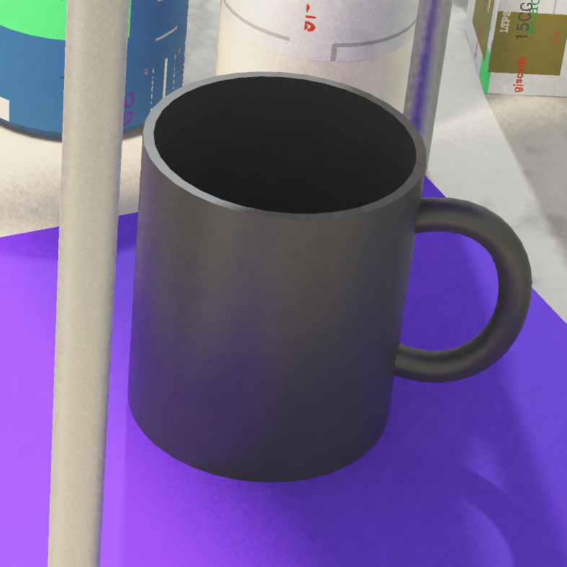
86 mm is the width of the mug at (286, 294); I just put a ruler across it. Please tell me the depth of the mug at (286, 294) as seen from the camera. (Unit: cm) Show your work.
Actual size ≈ 8.6 cm, as given
Opposite edges: (134, 269), (531, 292)
Size in pixels = √((531 - 134)² + (292 - 269)²) = 398 px
Focal length ≈ 2080 px
Depth = focal length · actual size / size in pixels = 2080 · 8.6 / 398 = 44.9 cm
